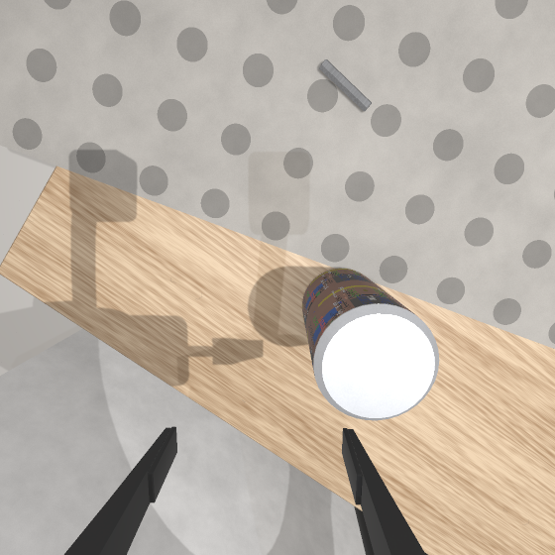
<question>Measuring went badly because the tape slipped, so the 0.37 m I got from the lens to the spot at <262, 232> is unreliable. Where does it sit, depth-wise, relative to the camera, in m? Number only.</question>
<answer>0.282</answer>
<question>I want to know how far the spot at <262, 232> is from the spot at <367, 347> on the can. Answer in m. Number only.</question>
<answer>0.146</answer>
